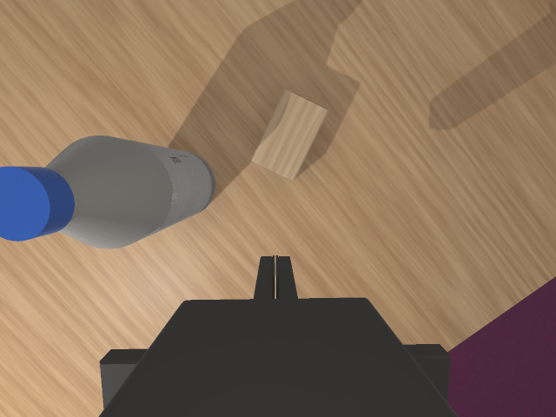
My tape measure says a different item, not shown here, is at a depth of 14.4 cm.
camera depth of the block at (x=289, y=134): 24.5 cm
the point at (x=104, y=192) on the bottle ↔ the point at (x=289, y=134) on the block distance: 15.2 cm
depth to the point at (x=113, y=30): 27.7 cm
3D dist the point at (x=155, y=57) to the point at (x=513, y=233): 39.8 cm
